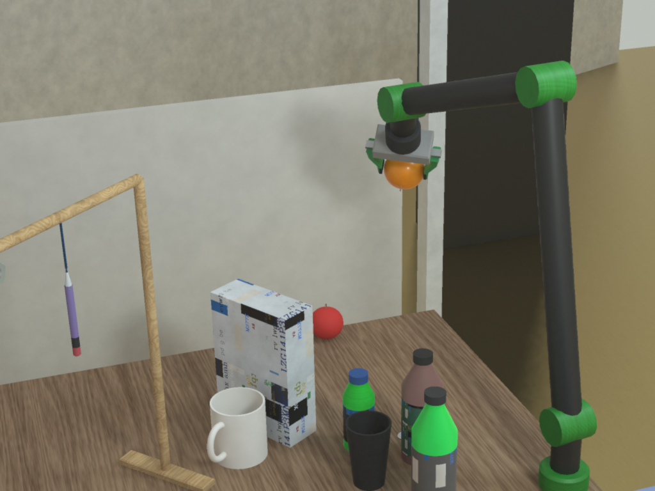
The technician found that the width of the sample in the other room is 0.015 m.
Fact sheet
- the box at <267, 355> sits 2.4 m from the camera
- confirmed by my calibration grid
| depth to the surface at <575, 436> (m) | 2.21 |
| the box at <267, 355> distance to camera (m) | 2.4 |
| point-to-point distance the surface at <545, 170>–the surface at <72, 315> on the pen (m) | 0.91 |
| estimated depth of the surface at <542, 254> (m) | 2.16 |
